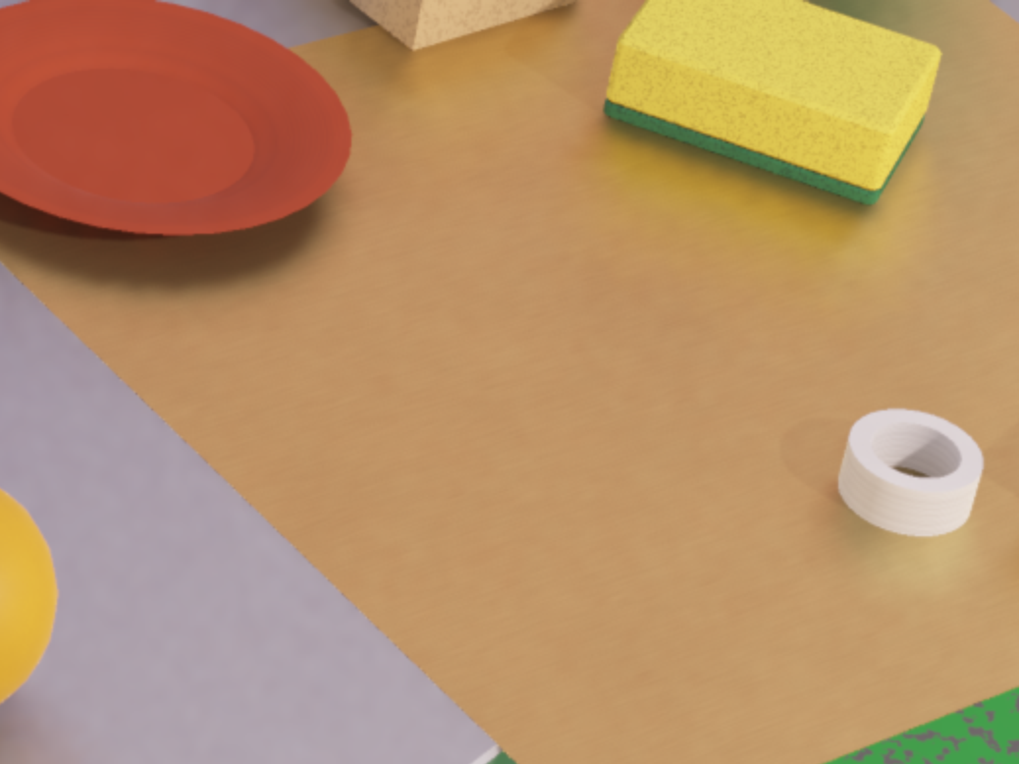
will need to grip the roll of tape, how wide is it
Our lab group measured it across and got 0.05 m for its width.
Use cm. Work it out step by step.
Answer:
Physical span = 5.0 cm (from the question)
So the width is 5.0 cm.
